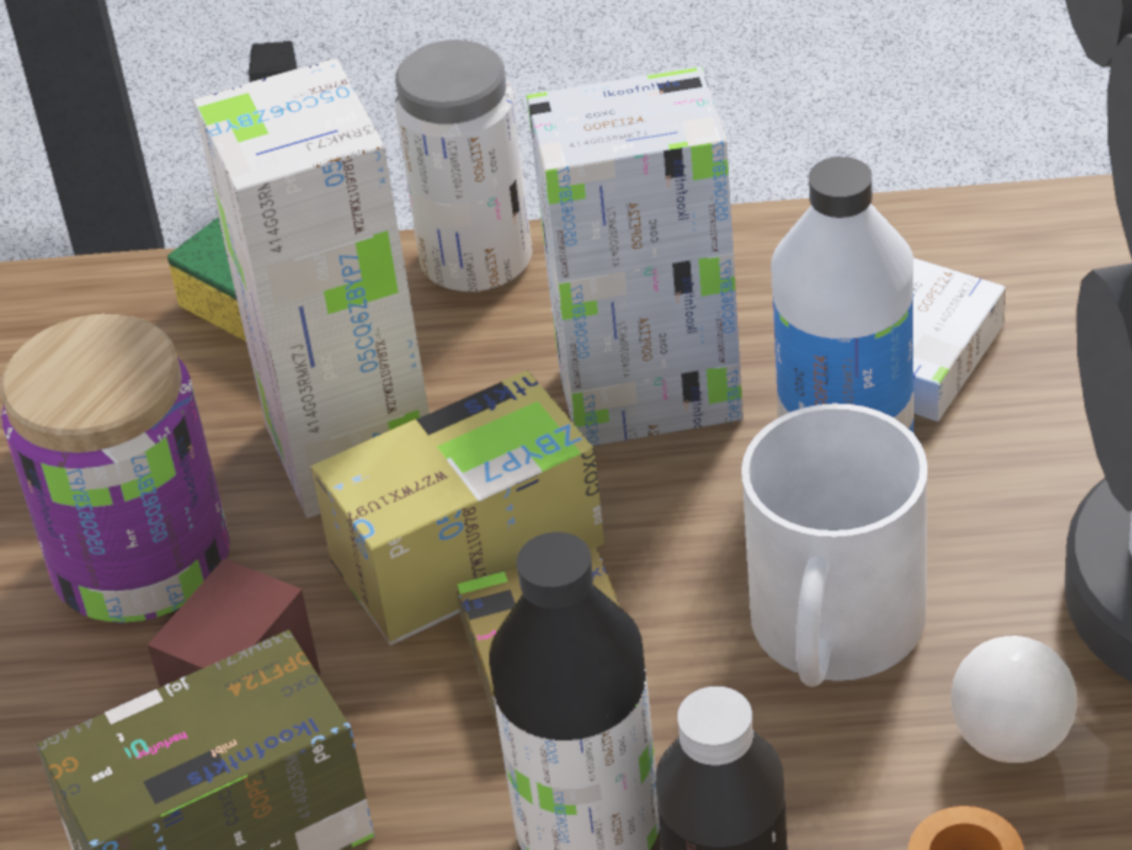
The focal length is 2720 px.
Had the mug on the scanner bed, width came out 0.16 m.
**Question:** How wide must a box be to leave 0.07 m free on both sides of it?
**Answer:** 0.3 m.

